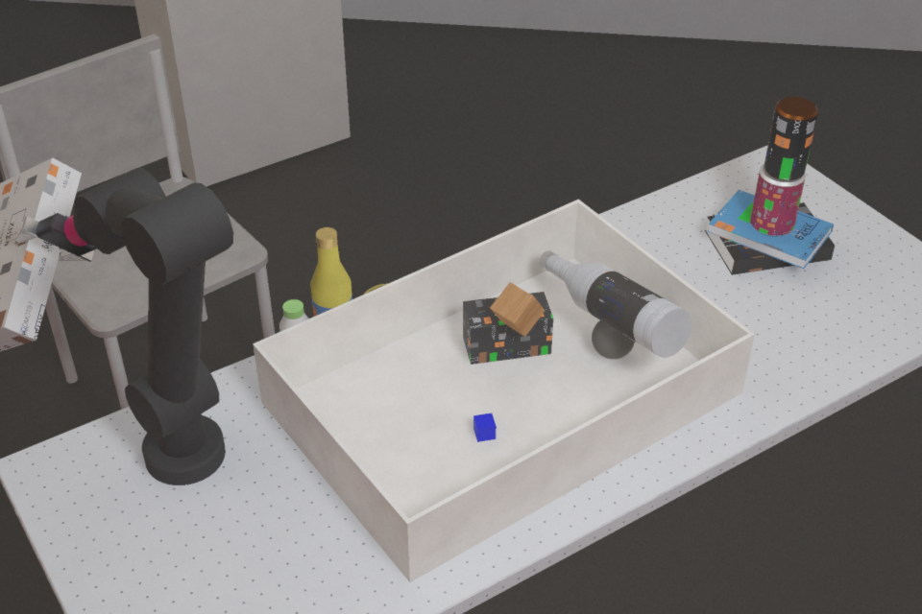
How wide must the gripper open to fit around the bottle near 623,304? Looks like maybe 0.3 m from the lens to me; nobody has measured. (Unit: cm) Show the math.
Depth ≈ 186.8 cm
Endpoints: (601, 320), (625, 277)
Apparent size = √((625 - 601)² + (320 - 277)²) = 49 px
Focal length ≈ 1270 px
Real size = depth · apparent size / focal length = 186.8 · 49 / 1270 = 7.2 cm
